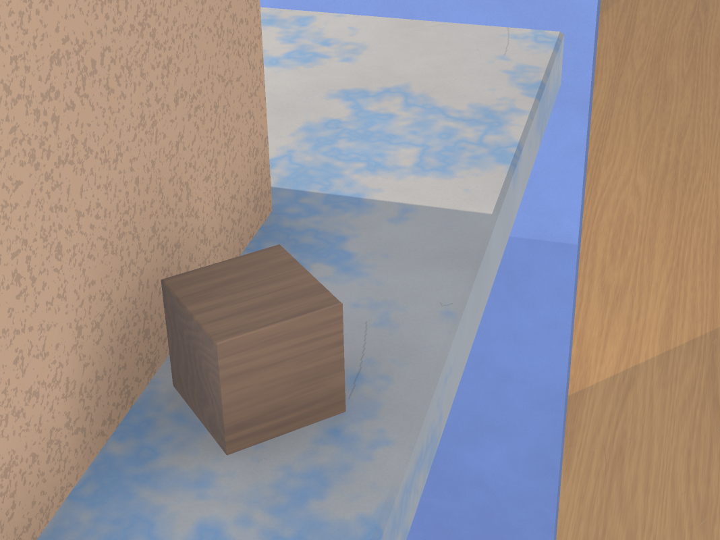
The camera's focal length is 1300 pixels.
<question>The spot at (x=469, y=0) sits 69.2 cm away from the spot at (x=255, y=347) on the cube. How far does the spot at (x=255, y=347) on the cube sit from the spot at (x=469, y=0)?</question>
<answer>69.2 cm</answer>
